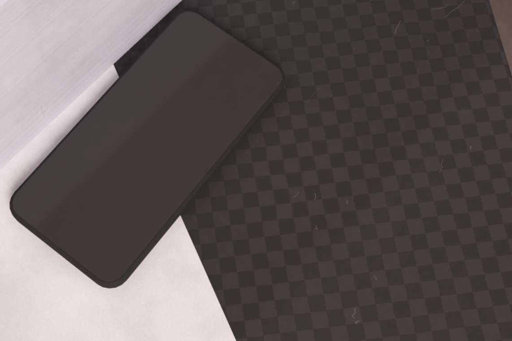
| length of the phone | 158 mm |
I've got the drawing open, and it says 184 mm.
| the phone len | 184 mm |
